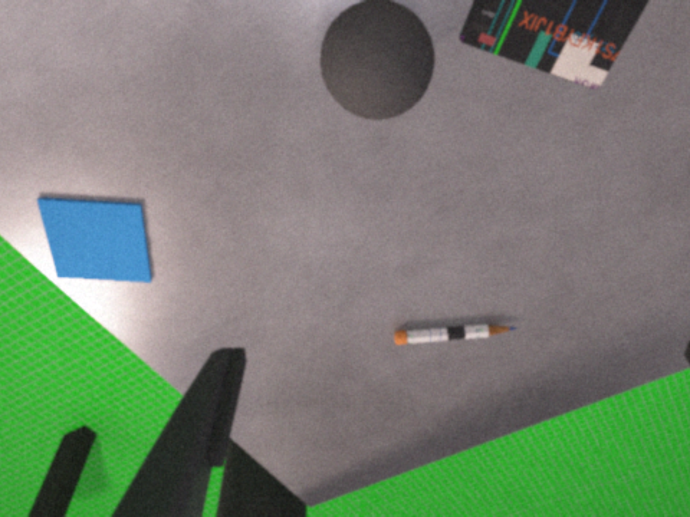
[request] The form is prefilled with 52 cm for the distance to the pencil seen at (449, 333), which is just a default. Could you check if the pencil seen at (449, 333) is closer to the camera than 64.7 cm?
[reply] yes
